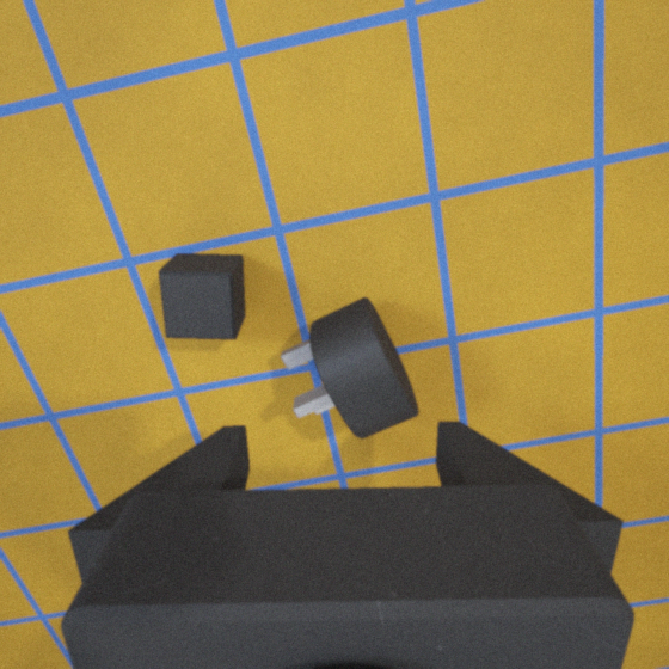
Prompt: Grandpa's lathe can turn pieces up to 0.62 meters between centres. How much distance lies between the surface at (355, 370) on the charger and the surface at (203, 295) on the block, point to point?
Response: roughly 0.056 meters

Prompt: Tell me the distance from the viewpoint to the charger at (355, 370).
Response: roughly 0.16 meters

